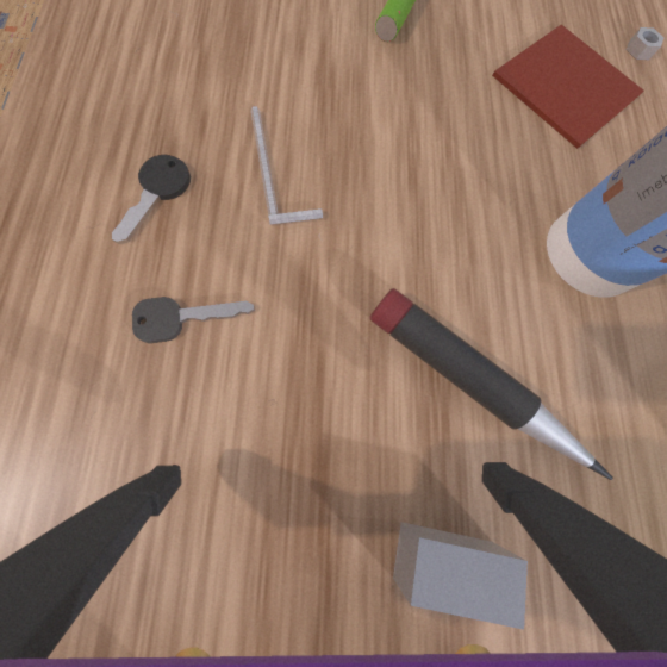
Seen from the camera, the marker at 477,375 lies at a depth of 5.8 inches.
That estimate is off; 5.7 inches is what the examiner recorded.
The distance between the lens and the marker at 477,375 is 5.7 inches.
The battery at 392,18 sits 7.9 inches from the camera.
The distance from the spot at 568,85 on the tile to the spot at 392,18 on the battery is 4.4 inches.
